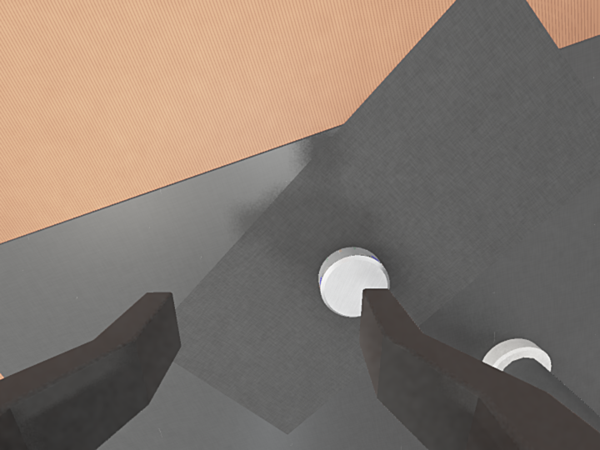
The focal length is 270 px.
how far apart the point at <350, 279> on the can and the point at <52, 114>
109.9 cm.
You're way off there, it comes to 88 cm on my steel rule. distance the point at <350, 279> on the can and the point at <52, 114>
88 cm.
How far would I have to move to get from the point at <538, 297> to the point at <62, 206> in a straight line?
105.7 cm.
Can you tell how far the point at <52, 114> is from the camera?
69.7 cm.
